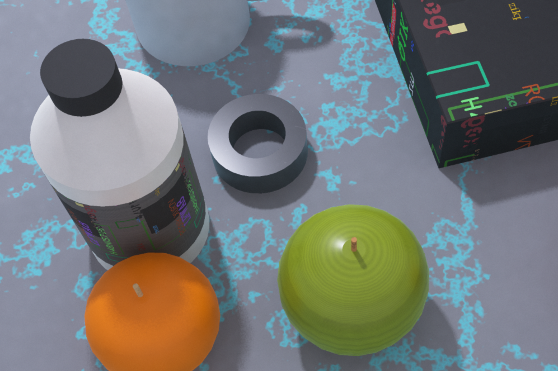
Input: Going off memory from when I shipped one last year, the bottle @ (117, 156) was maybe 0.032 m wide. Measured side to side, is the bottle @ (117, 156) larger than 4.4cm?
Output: yes
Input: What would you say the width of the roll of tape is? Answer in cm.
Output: about 5.4cm
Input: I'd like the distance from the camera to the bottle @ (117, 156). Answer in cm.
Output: about 36.5cm
